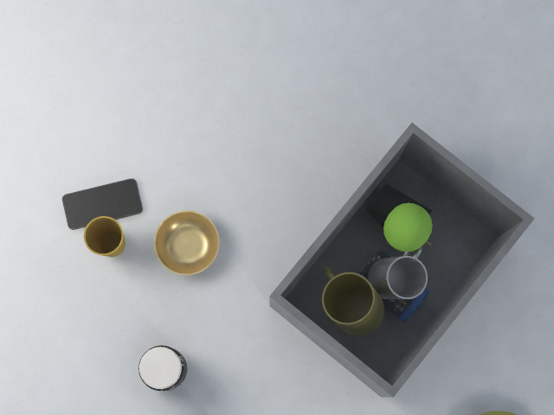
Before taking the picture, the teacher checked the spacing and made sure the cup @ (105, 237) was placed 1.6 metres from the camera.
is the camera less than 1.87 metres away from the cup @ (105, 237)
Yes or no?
Yes.

